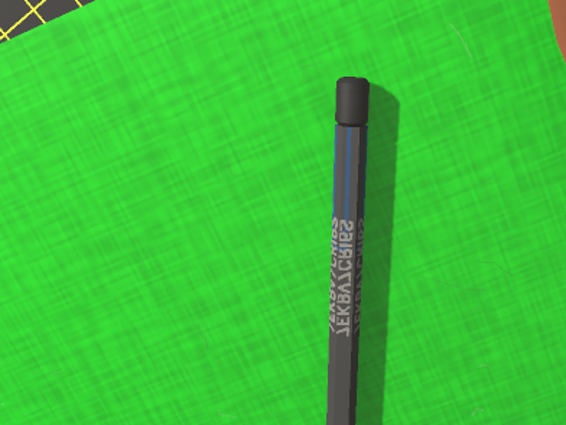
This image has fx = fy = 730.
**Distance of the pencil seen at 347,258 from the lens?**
approximately 0.189 m

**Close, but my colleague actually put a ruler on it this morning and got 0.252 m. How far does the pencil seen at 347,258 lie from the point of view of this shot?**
0.252 m

